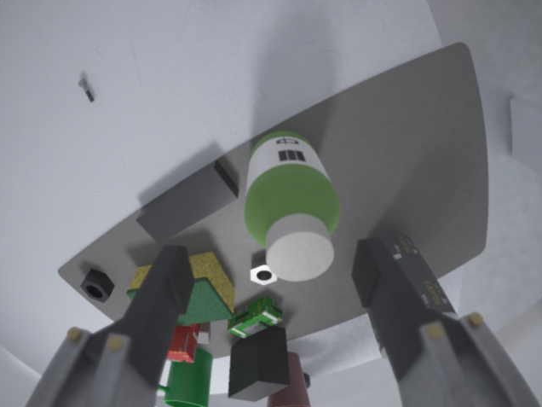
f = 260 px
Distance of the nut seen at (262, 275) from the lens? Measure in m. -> It's 0.259m away.
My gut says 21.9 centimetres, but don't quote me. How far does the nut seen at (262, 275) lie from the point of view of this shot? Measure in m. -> Roughly 0.259m from the viewpoint.
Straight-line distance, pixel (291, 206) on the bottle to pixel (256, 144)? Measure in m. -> roughly 0.091m
